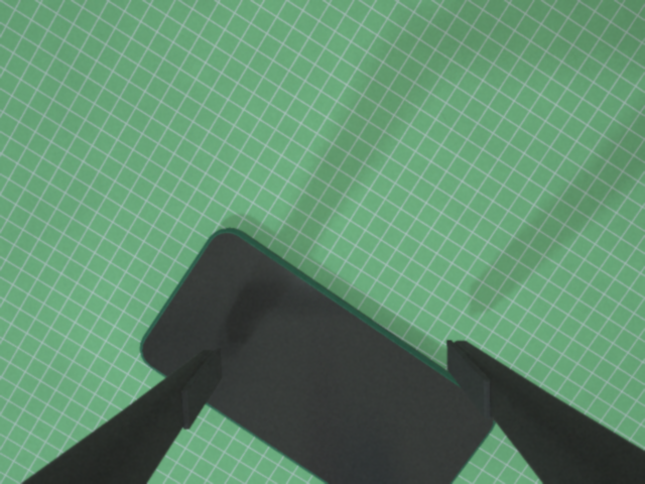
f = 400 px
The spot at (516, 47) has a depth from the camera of 17.4 centimetres.
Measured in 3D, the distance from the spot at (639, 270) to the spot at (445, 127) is 11 centimetres.
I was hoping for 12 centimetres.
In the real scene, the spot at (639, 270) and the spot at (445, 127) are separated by 11 centimetres, point to point.
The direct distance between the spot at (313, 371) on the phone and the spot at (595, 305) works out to 13.2 centimetres.
